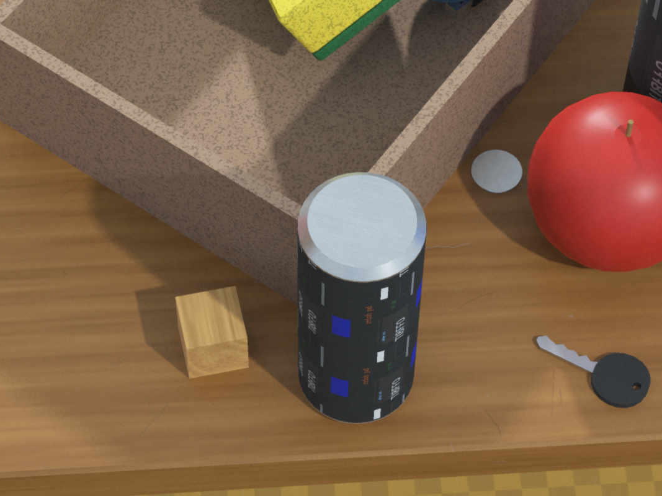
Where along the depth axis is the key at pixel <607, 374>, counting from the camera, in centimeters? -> 102.4 cm.
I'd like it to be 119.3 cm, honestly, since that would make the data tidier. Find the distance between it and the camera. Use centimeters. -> 102.4 cm.
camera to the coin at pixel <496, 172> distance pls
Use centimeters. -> 108.4 cm.
